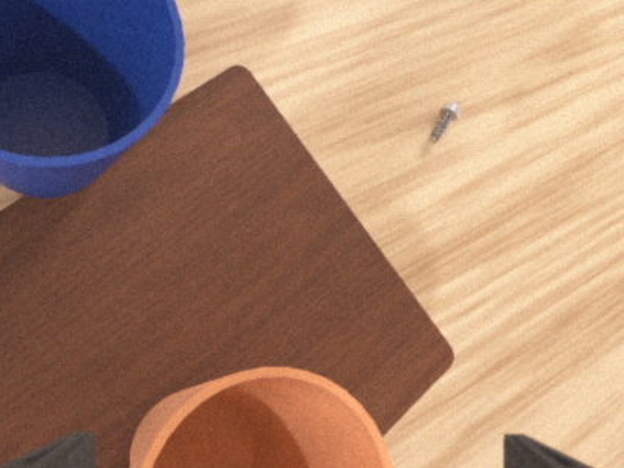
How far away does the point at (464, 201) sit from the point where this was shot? 39 cm
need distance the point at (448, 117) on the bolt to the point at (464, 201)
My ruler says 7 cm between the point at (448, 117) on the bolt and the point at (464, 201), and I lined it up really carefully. 7 cm
